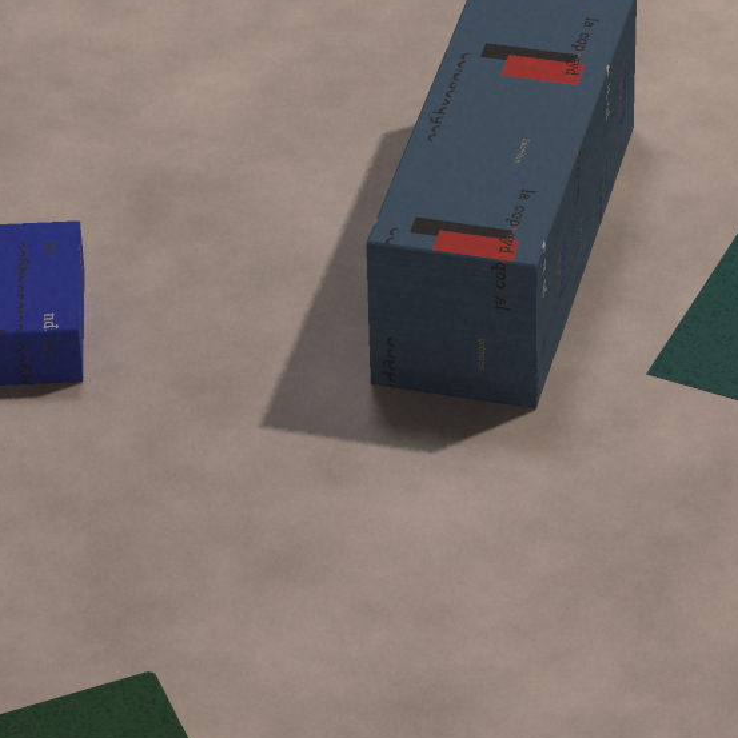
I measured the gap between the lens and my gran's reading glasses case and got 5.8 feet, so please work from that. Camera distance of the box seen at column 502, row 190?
5.5 feet
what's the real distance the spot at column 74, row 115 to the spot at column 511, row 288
1 foot
